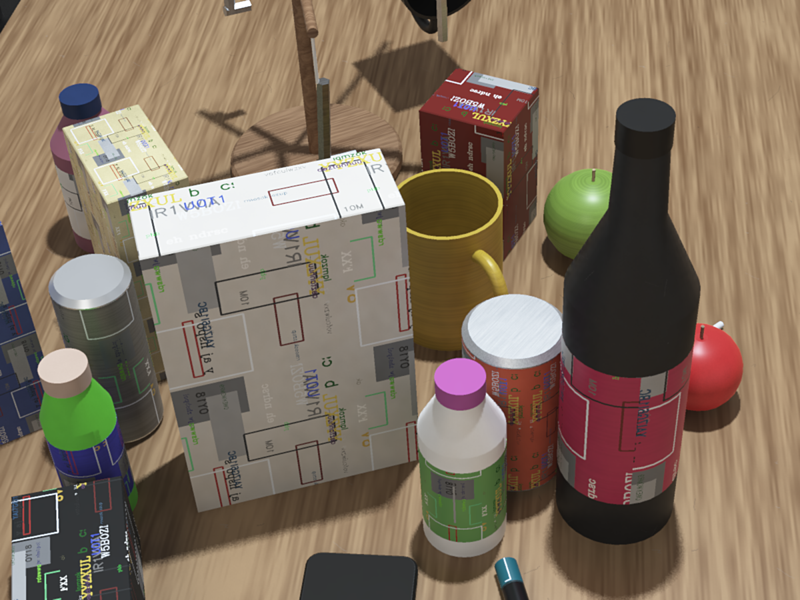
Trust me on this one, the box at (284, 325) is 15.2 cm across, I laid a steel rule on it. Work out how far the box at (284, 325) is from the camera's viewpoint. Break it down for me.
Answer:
True size ≈ 15.2 cm (as stated)
Opposite edges: (162, 355), (411, 304)
Size in the image = √((411 − 162)² + (355 − 304)²) = 254 px
Focal length ≈ 1380 px
Distance = focal length × true size ÷ size in the image = 1380 × 15.2 ÷ 254 = 82.6 cm
